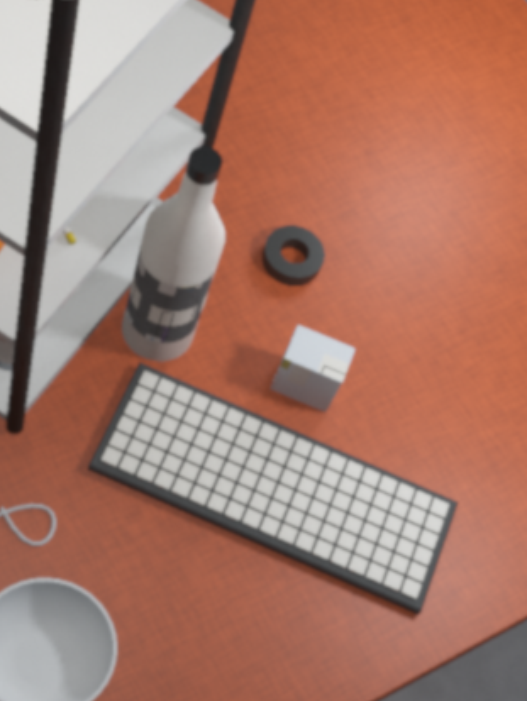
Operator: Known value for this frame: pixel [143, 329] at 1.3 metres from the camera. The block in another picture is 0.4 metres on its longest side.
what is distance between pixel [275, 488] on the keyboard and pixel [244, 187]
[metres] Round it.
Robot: 0.3 metres.
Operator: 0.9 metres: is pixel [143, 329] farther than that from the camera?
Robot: Yes.
